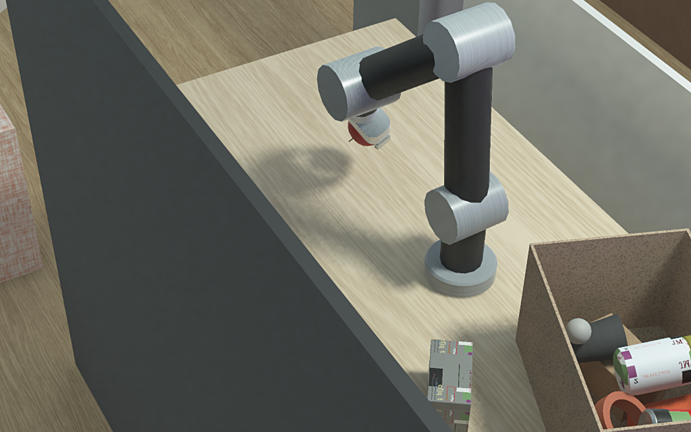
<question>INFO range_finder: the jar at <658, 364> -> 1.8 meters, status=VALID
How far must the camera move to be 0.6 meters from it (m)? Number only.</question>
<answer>1.2</answer>
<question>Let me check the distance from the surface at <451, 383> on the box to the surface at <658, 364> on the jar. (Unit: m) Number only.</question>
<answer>0.3</answer>
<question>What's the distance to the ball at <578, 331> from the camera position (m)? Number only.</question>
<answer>1.9</answer>
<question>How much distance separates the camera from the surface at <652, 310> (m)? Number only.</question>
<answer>2</answer>
